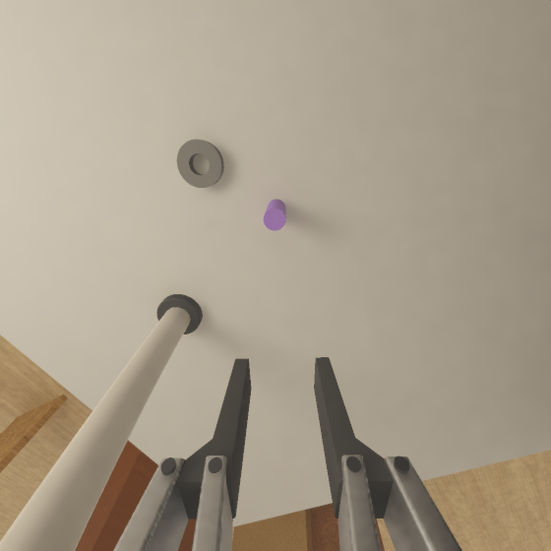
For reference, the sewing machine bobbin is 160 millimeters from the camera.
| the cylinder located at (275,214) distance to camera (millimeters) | 365 |
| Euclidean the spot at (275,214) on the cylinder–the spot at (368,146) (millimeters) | 190 |
